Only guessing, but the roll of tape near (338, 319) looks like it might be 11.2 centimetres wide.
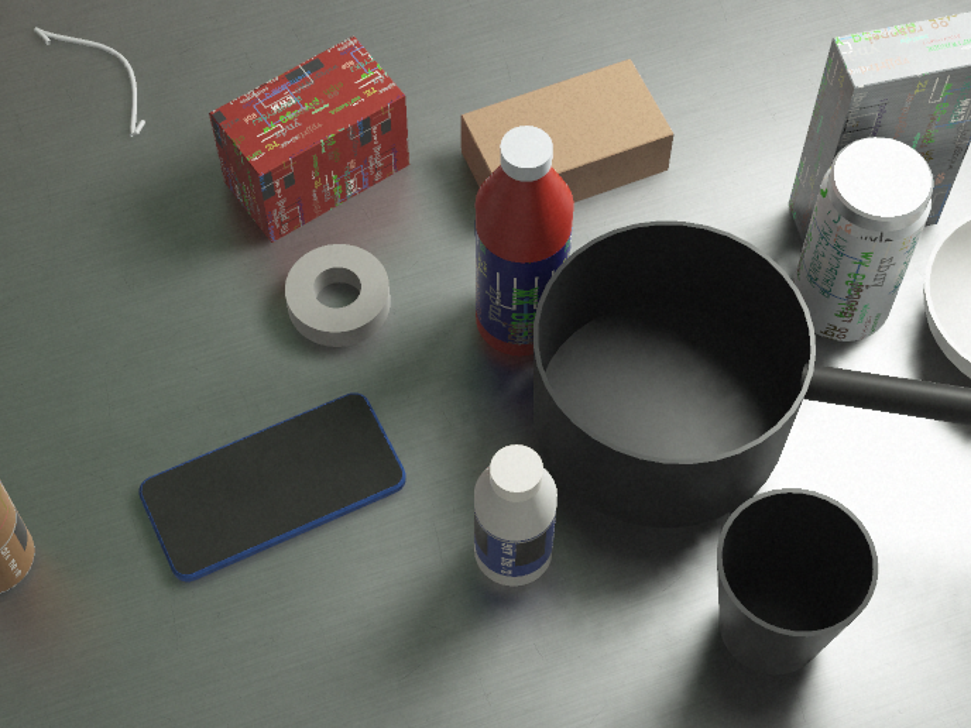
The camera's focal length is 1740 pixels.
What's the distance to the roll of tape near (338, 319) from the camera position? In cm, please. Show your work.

Actual size ≈ 6.8 cm
Edges: (285, 295), (388, 295)
Size in pixels = 388 - 285 = 103 px
Depth = focal length * actual size / size in pixels = 1740 * 6.8 / 103 = 114.9 cm
